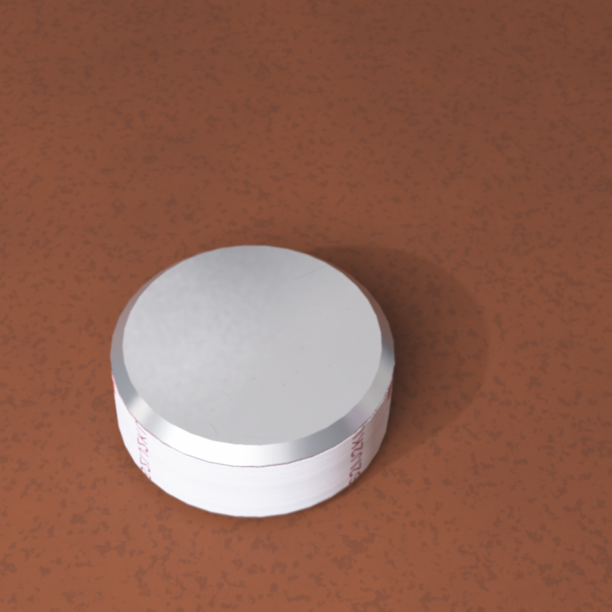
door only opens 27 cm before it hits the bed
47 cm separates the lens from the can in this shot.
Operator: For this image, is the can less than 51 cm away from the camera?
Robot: Yes
